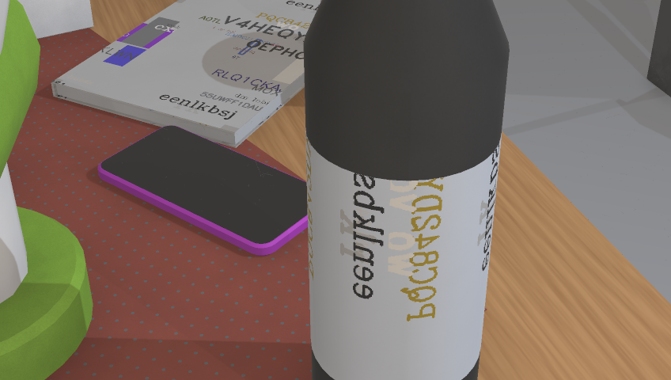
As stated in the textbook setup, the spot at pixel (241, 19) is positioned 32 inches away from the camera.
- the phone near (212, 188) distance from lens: 25 inches
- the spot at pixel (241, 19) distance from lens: 32 inches
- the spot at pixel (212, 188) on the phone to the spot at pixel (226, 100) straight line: 4 inches
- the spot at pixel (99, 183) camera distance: 25 inches
